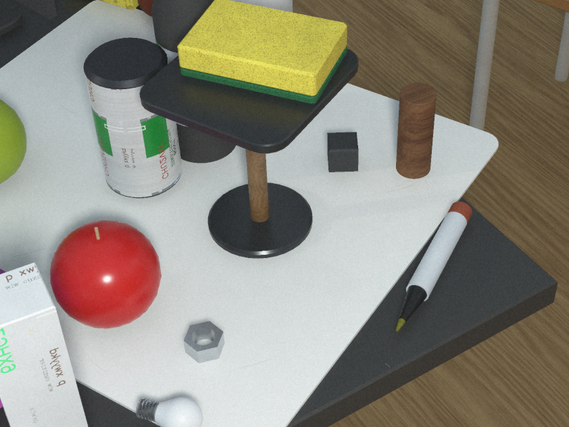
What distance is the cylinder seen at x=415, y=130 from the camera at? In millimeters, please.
879 millimeters.
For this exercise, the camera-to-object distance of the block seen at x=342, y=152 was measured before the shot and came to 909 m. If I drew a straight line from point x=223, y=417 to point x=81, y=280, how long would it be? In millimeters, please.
138 millimeters.
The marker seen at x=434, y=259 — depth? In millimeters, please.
826 millimeters.
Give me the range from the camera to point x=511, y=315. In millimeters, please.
822 millimeters.
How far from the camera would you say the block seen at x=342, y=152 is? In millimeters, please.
I think there's been a mix-up: it looks like 909 millimeters, not 909 m.
